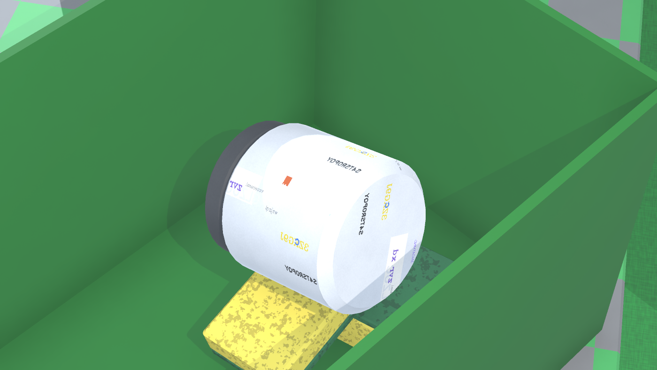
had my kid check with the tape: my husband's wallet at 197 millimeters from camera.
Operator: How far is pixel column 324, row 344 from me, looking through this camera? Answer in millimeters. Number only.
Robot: 787
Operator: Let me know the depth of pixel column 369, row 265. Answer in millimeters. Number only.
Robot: 729
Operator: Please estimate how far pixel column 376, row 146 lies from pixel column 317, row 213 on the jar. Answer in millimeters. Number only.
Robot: 222
